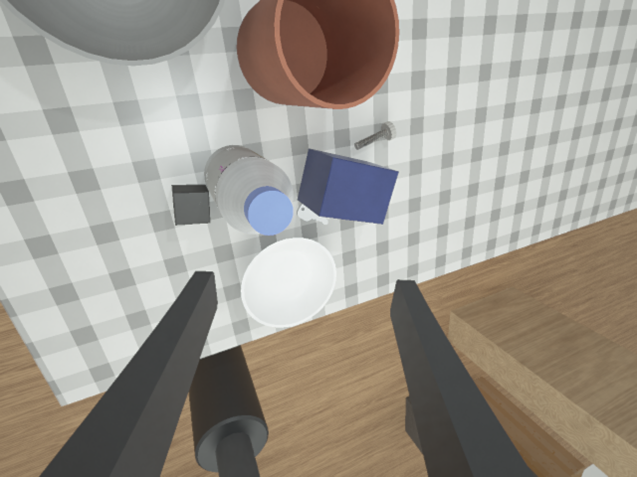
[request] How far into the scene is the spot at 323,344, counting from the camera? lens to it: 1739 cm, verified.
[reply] It looks closer to 1739mm, so I'd double-check that 1739 cm.
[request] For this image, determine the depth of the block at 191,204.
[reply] 292mm
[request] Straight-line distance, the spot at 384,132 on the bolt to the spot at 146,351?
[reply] 326mm
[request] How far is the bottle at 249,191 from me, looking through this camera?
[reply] 228mm
